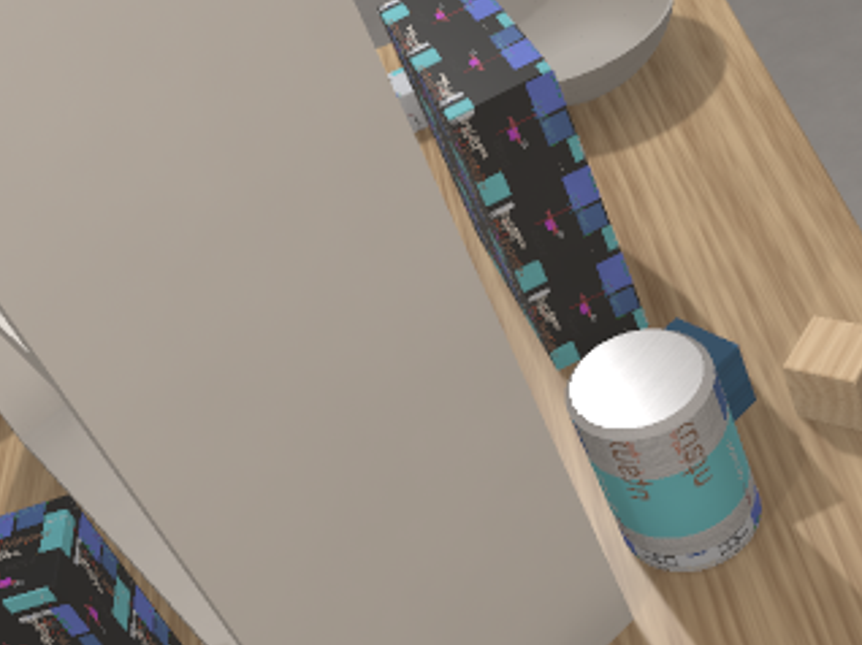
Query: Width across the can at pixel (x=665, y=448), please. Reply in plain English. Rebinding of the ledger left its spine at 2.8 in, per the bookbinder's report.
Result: Width-wise, the can at pixel (x=665, y=448) comes in at 2.7 in.
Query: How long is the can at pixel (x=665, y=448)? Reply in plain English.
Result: The true length of the can at pixel (x=665, y=448), not its pixel size, is 4.9 in.
